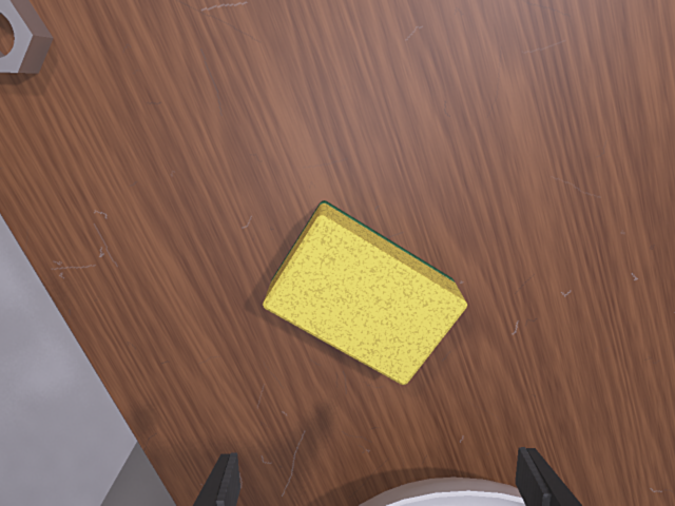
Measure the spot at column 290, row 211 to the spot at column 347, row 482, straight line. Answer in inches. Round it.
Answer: 7
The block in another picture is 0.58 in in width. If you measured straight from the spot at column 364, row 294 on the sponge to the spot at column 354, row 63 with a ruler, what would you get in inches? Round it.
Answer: 4
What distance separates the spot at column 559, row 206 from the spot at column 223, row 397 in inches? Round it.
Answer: 9
